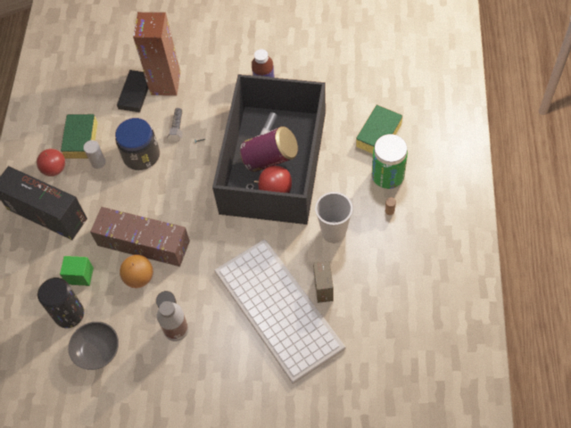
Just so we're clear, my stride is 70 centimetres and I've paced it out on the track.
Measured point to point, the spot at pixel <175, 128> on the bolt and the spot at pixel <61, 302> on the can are 51 centimetres apart.
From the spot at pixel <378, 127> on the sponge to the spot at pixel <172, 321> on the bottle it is 65 centimetres.
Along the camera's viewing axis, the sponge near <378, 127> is 198 centimetres out.
